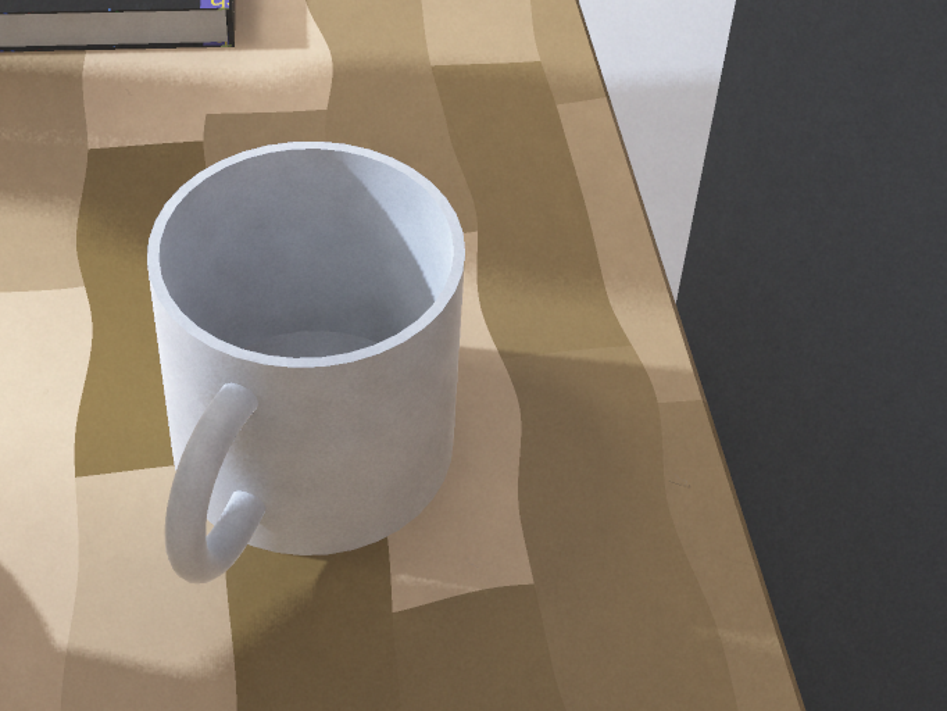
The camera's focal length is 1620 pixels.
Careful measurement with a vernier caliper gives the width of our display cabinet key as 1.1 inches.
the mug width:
3 inches
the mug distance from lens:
19.1 inches
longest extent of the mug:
4.4 inches
